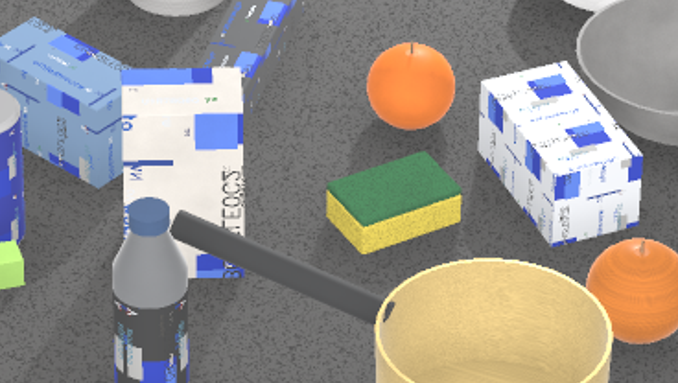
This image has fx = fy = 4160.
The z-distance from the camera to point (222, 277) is 3.17 m.
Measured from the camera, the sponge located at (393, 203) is 3.2 m away.
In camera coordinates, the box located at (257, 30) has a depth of 3.38 m.
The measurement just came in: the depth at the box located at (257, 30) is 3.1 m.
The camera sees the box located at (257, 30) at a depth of 3.1 m.
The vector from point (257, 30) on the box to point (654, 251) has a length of 0.42 m.
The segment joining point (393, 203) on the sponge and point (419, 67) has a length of 0.13 m.
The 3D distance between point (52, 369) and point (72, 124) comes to 0.23 m.
